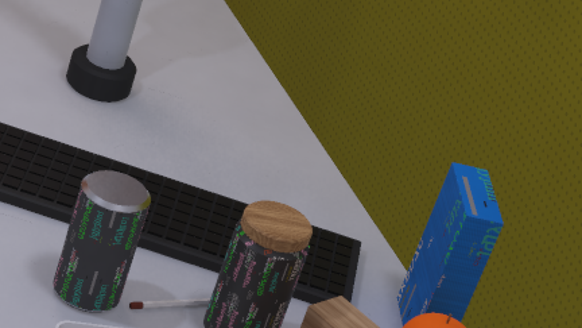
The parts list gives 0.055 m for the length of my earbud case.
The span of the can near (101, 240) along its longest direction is 0.13 m.
